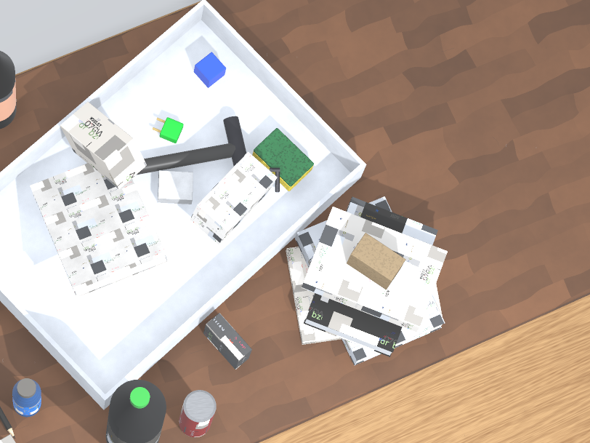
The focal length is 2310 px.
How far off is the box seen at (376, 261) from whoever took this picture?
Approximately 3.77 metres.
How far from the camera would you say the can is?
Approximately 3.71 metres.
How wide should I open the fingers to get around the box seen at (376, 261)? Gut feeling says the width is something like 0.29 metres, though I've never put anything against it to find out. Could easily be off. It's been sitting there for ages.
Approximately 0.08 metres.
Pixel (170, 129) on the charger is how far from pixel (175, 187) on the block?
Approximately 0.1 metres.
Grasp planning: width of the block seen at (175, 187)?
Approximately 0.06 metres.
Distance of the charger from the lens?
Approximately 3.94 metres.
